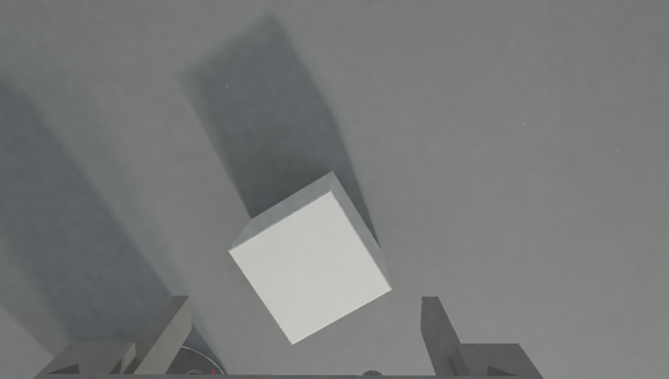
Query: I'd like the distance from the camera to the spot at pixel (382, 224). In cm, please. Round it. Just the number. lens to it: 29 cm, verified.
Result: 29
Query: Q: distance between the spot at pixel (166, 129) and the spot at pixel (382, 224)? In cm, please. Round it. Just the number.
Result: 15
